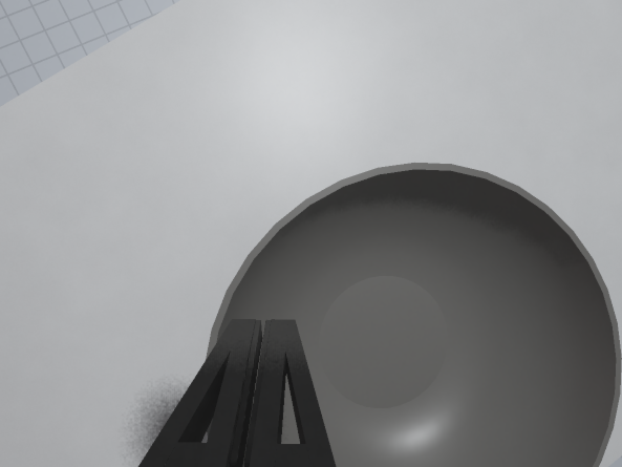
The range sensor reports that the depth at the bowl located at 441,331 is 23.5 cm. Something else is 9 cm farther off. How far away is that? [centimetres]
32.5
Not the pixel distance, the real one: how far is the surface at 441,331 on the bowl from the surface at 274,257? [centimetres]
12
